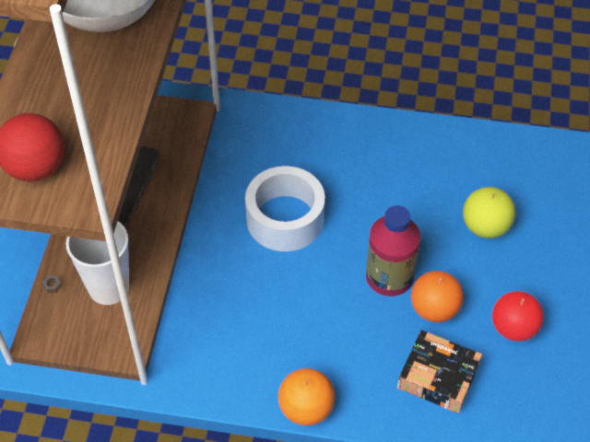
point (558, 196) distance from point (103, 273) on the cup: 0.608 metres
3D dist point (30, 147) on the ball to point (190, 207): 0.427 metres
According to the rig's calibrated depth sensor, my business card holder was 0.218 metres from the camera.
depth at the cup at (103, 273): 1.285 metres
